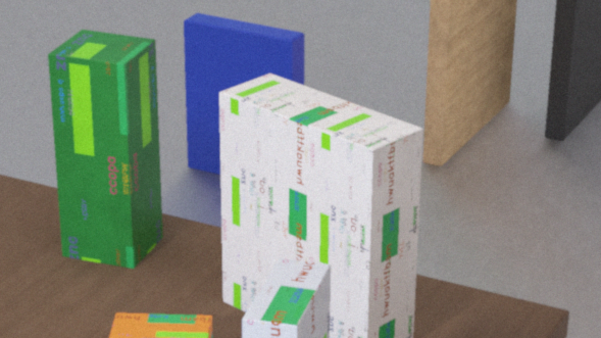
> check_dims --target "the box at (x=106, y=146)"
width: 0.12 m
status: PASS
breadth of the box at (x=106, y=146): 0.12 m.
